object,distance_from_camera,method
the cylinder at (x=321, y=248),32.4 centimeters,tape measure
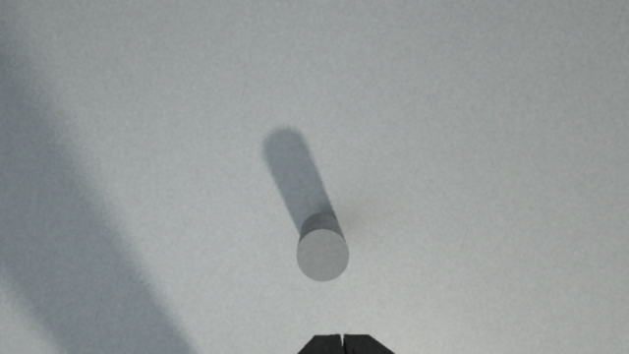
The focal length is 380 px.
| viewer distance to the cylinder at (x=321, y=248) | 32.4 centimeters. |
